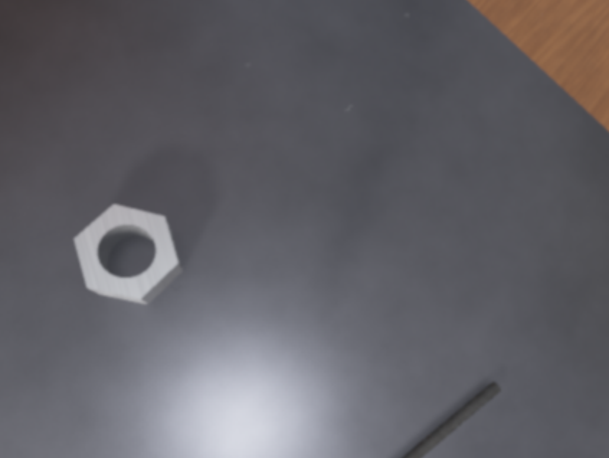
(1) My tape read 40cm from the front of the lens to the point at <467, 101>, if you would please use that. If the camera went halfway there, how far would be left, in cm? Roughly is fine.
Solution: 20
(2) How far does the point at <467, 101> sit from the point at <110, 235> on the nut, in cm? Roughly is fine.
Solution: 28
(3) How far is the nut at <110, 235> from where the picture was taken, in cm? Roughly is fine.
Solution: 32
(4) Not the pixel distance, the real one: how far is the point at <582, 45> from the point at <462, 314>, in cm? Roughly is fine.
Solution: 154
